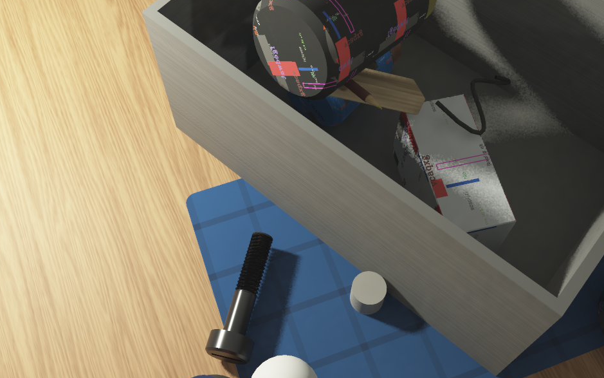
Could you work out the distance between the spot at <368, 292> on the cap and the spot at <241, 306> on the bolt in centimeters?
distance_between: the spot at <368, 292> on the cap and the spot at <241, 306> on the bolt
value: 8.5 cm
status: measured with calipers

8.5 cm

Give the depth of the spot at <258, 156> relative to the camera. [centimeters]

about 47.2 cm

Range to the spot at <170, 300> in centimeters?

about 48.6 cm

